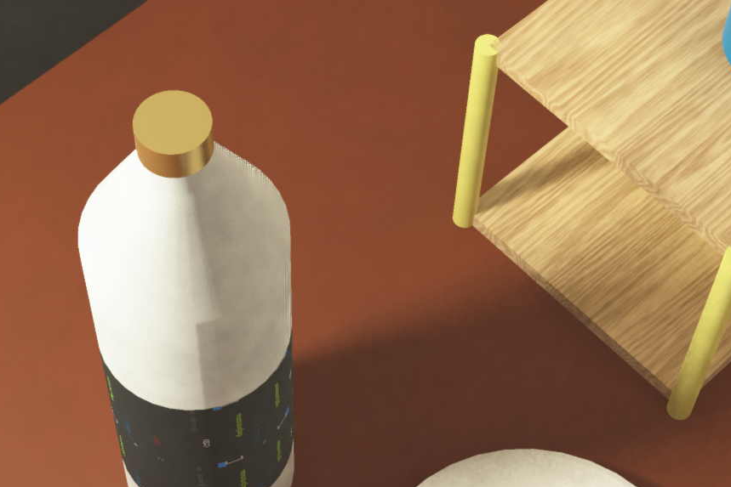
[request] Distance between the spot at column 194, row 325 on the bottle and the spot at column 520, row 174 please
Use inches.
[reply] Measured point to point, the spot at column 194, row 325 on the bottle and the spot at column 520, row 174 are 14 inches apart.
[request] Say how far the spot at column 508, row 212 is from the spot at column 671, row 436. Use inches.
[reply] The direct distance between the spot at column 508, row 212 and the spot at column 671, row 436 works out to 6.3 inches.
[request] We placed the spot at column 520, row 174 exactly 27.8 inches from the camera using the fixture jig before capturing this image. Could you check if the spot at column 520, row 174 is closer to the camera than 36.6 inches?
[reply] Yes.
